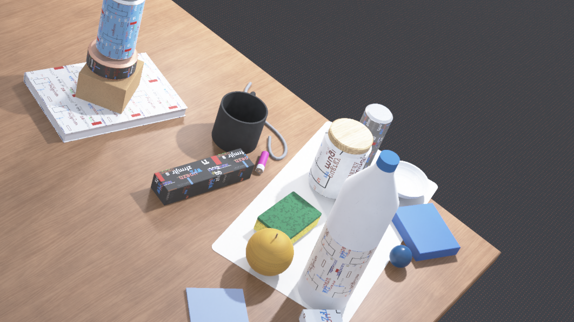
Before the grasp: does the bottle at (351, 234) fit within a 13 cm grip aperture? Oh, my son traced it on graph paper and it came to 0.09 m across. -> Yep
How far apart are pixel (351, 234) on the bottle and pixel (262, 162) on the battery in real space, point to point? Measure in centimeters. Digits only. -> 38
